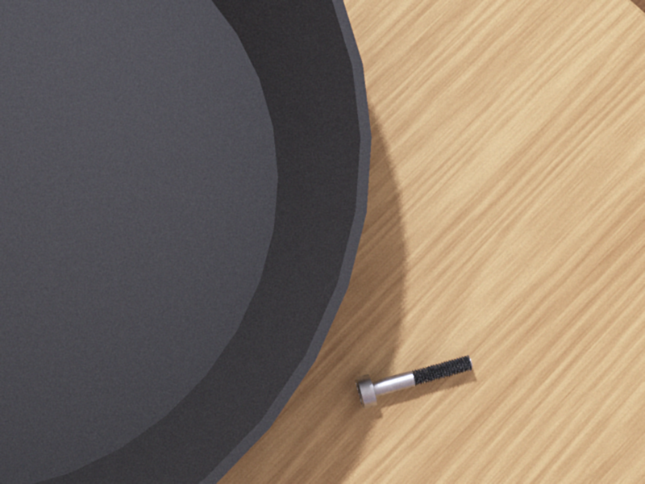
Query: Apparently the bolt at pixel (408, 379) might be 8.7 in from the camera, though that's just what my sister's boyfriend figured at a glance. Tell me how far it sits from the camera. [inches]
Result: 13.3 in.
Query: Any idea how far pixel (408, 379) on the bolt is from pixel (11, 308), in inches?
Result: 4.7 in.
